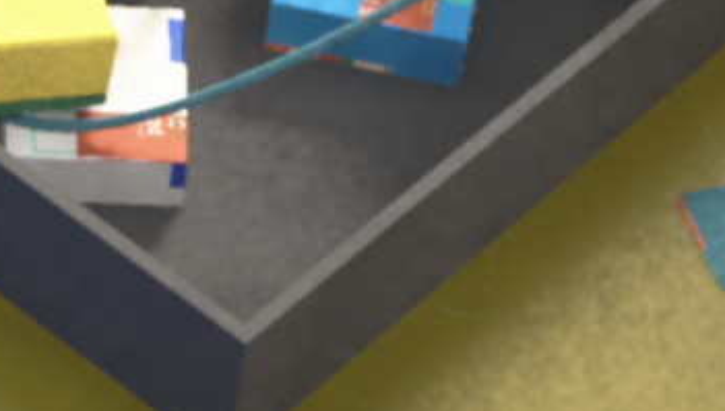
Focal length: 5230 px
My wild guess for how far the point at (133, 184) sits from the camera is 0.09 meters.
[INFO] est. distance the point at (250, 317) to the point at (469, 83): 0.17 meters.
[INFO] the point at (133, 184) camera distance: 2.15 meters.
